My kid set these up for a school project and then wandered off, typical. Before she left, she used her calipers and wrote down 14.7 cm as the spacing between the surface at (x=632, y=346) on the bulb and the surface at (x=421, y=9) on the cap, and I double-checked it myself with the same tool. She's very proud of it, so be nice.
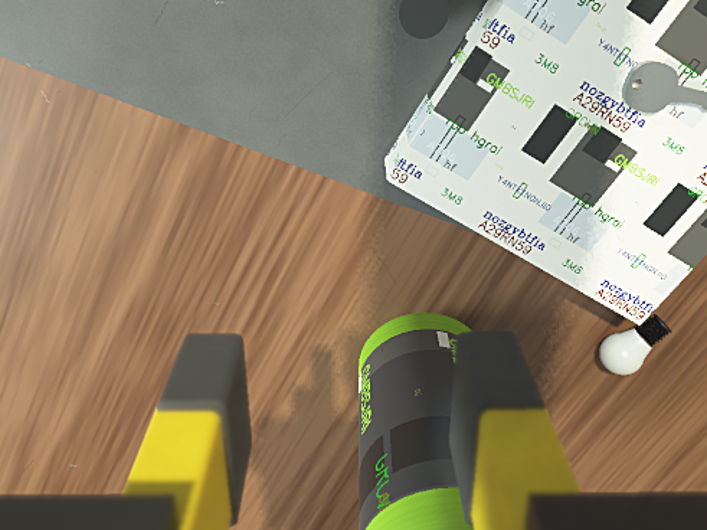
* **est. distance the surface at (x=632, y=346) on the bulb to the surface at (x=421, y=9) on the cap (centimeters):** 14.7
